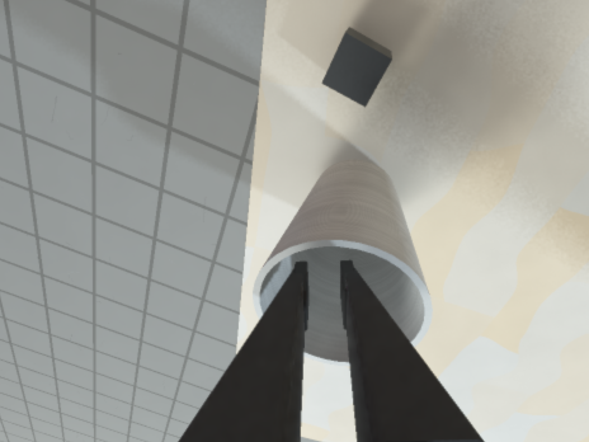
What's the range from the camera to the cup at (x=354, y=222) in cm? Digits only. 13.7
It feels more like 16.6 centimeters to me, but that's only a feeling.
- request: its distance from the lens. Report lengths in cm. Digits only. 13.7
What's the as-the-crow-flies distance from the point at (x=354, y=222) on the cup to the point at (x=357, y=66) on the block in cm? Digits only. 7.5
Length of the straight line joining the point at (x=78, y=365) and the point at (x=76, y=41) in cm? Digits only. 36.3
